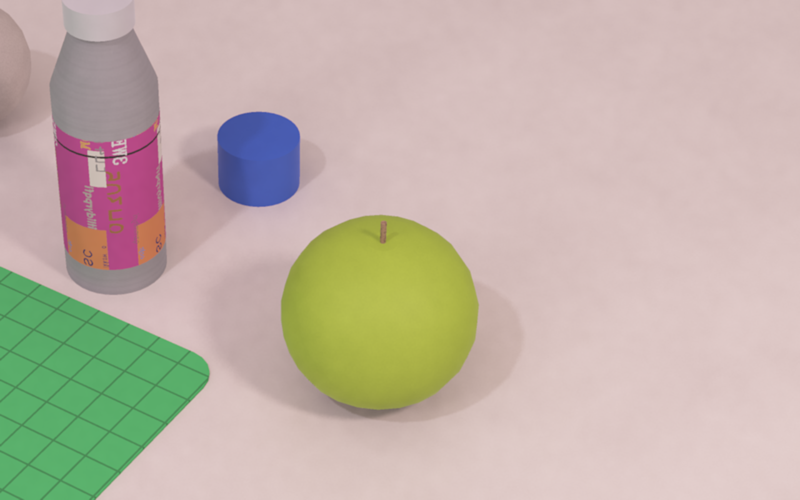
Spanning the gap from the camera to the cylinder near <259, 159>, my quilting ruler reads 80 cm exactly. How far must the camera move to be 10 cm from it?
70 cm
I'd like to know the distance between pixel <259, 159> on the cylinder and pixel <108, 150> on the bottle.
9.4 cm
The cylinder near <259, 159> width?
3.5 cm
